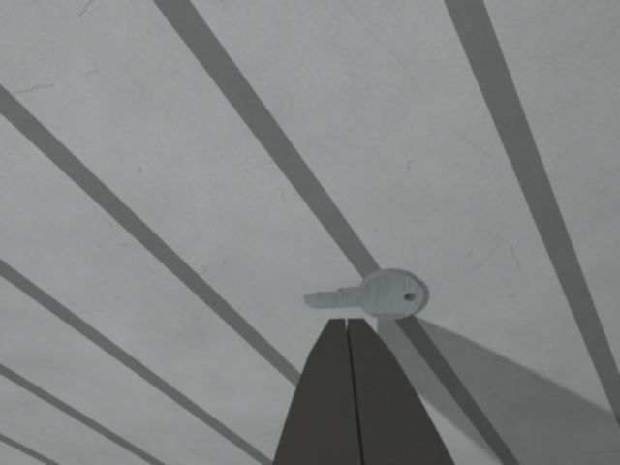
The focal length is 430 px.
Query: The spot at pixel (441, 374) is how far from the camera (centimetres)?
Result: 17.1 centimetres
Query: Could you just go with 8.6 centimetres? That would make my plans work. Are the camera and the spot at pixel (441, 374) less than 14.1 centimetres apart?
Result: no
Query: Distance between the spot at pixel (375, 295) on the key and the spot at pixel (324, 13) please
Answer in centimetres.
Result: 8.6 centimetres
